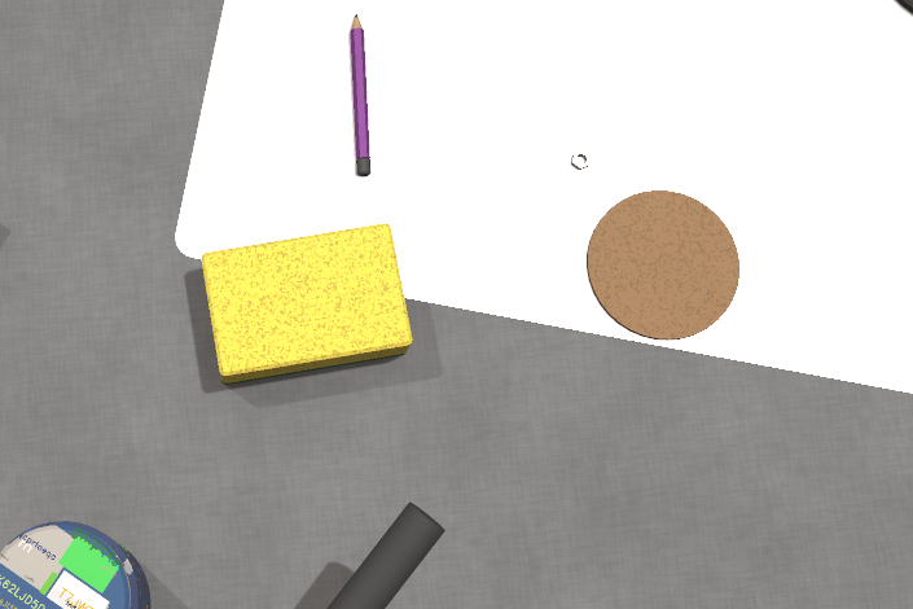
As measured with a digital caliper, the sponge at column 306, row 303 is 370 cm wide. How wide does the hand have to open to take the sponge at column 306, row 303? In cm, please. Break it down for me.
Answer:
370 cm can't be right, so I'll go by the picture.
Distance ≈ 96.7 cm
Edges: (296, 238), (317, 368)
Size in the image = √((317 − 296)² + (368 − 238)²) = 132 px
Focal length ≈ 1730 px
Physical size = distance × size in the image / focal length = 96.7 × 132 / 1730 = 7.4 cm
